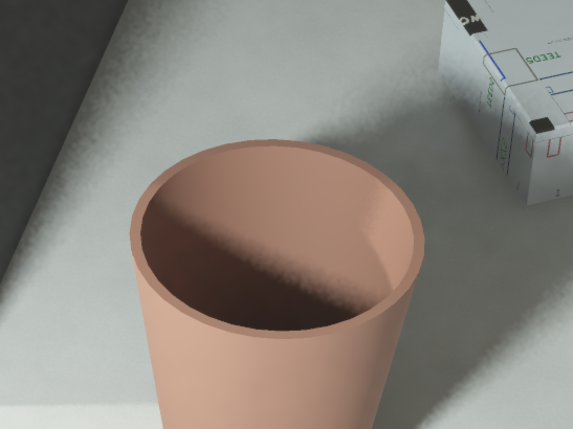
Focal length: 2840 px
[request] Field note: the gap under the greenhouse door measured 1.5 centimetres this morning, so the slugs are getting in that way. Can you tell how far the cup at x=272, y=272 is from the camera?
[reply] About 83 centimetres
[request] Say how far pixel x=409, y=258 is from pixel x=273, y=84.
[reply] About 20 centimetres
